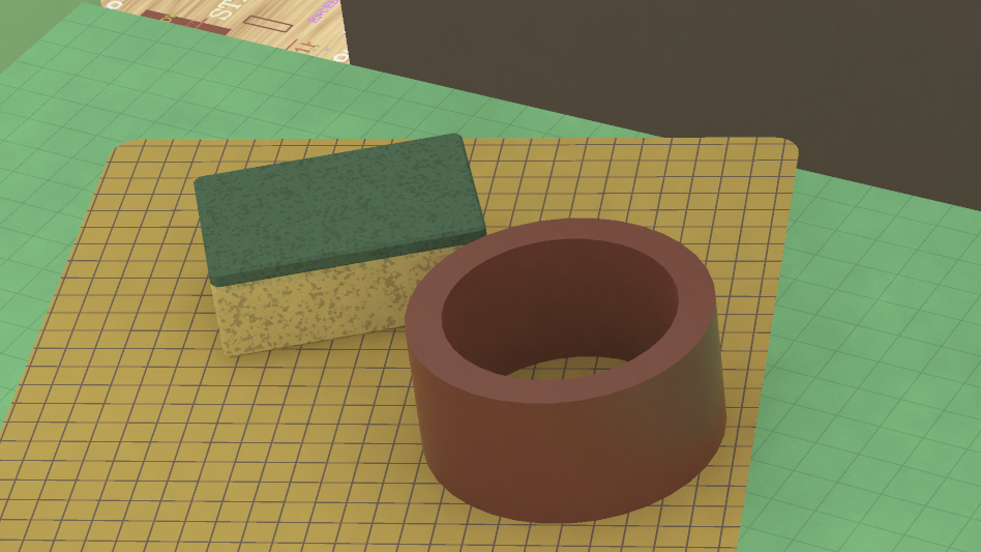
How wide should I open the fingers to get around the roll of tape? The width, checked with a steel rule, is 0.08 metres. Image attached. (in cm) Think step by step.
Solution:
Real span = 8.0 cm (as stated)
Answer: 8.0 cm
